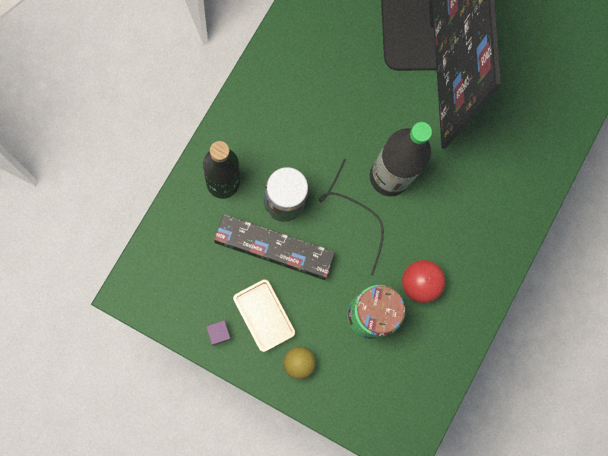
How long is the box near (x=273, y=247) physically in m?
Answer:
0.21 m
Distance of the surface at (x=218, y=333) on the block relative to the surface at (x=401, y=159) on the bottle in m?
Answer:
0.44 m
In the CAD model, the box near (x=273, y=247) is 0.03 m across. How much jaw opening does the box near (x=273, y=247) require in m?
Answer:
0.03 m
